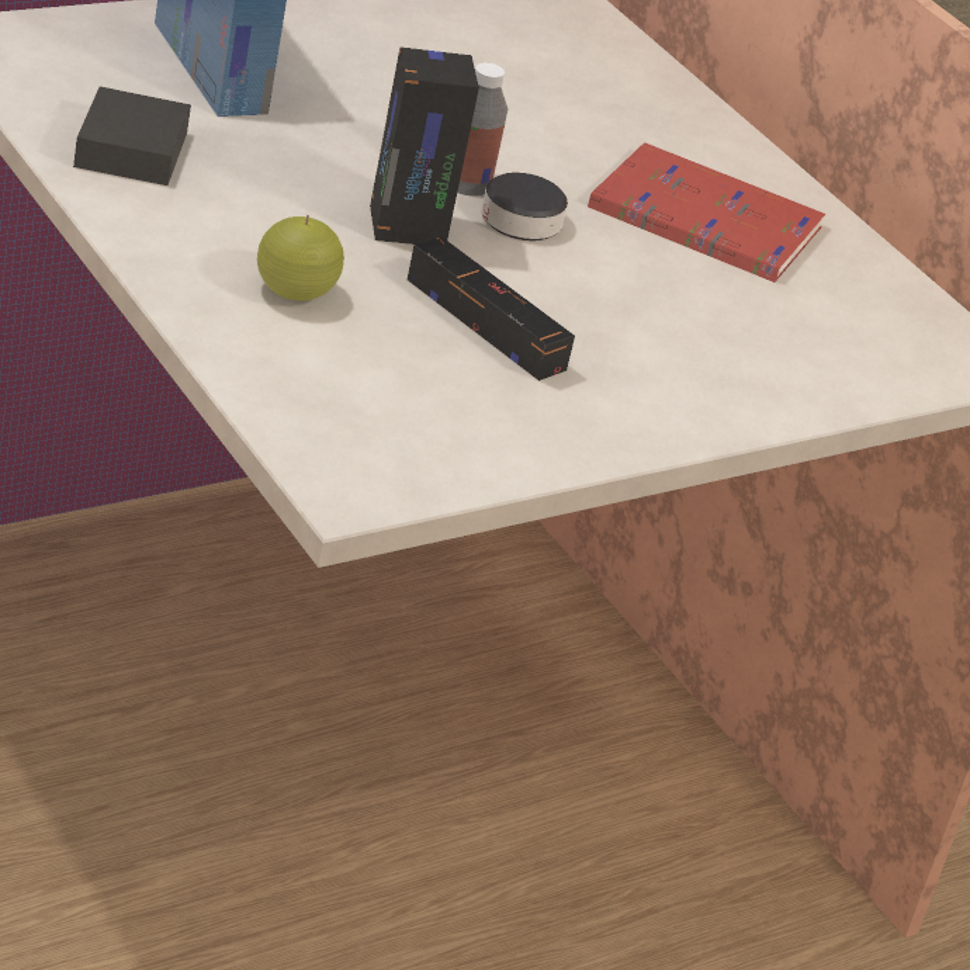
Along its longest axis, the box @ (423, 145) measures 0.6 feet.
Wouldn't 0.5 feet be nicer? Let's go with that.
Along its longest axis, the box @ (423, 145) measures 0.6 feet.
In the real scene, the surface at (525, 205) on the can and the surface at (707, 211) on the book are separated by 0.7 feet, point to point.
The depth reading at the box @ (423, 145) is 8.5 feet.
